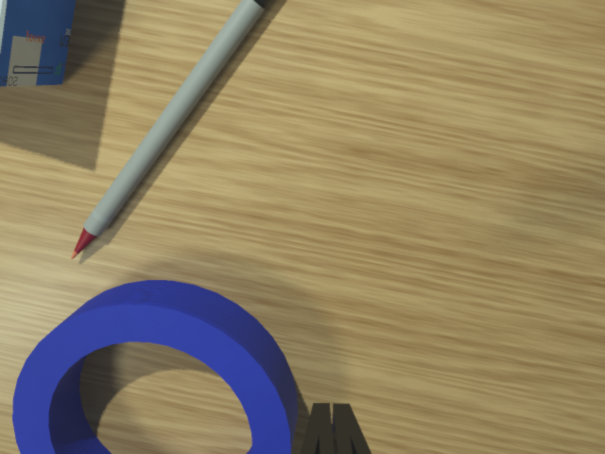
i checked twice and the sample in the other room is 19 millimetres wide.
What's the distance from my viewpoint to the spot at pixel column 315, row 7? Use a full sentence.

Relative to the camera, the spot at pixel column 315, row 7 sits at a depth of 183 millimetres.

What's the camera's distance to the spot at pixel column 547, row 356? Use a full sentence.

The spot at pixel column 547, row 356 has a depth from the camera of 207 millimetres.

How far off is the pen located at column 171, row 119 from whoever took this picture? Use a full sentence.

The pen located at column 171, row 119 sits 190 millimetres from the camera.

